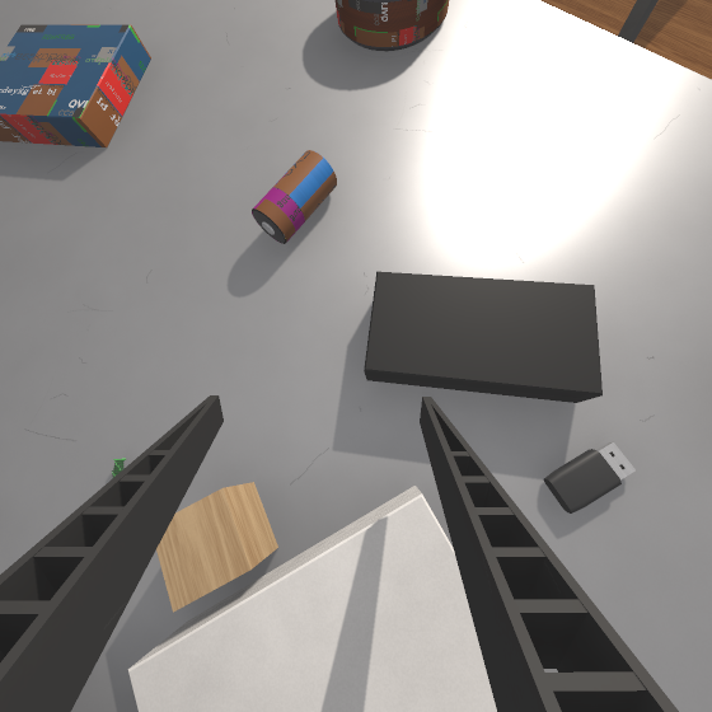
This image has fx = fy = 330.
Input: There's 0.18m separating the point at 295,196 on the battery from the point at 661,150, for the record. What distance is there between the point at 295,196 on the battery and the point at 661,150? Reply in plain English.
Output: Using the given value, 0.18m.
